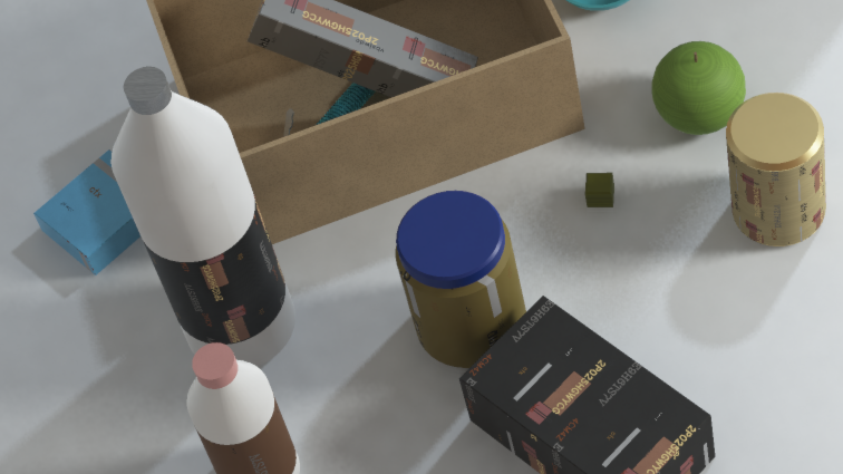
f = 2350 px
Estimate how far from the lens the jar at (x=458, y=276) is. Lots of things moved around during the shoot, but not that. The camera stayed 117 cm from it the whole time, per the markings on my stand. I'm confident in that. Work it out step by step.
Distance from the camera = 117.0 cm (your figure)
So the depth is 117.0 cm.
